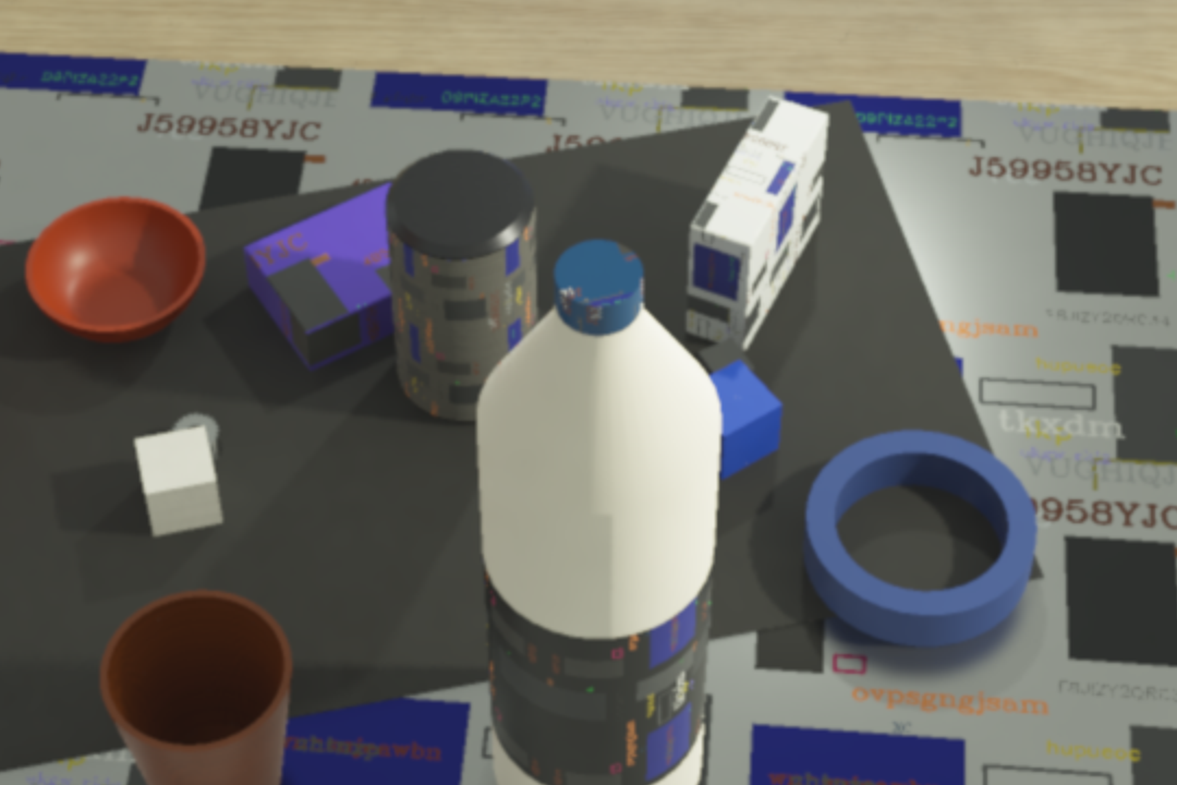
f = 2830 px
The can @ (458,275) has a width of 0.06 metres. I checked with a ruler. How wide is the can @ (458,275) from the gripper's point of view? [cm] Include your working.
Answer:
Actual span = 6.0 cm (from the question)
No estimate is needed, so the answer is 6.0 cm.
